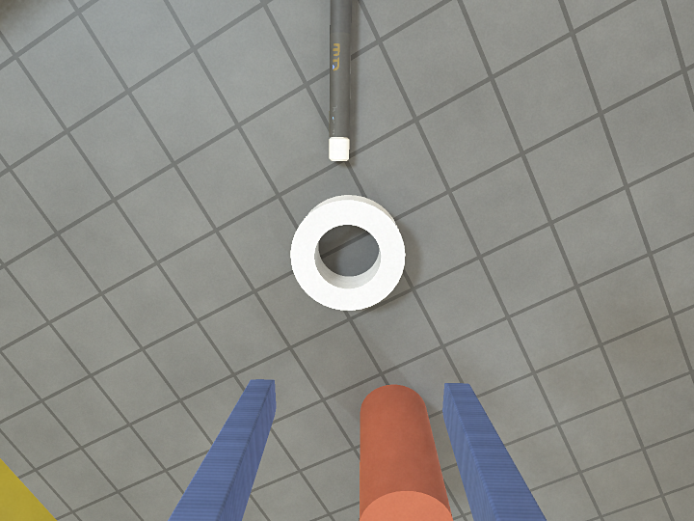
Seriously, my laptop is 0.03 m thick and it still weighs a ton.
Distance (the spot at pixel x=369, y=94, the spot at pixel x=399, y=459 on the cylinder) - 0.17 m
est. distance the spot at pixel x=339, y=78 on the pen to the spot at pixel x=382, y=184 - 0.05 m
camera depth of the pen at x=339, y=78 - 0.18 m
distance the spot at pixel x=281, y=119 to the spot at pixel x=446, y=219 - 0.1 m
